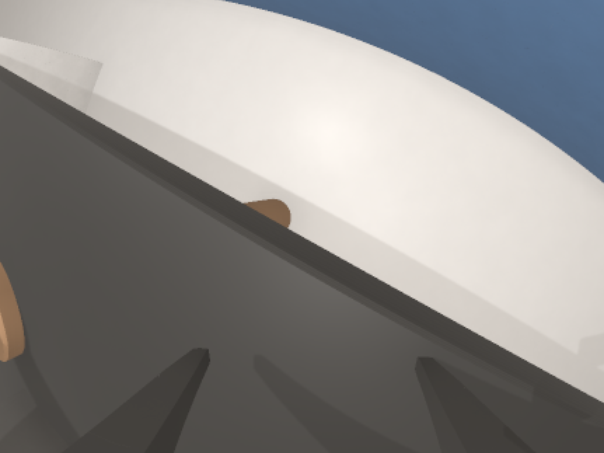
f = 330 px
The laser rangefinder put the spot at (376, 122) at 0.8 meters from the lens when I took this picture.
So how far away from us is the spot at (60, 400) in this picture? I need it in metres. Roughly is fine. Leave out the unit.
0.21
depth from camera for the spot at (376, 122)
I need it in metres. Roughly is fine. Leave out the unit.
0.8
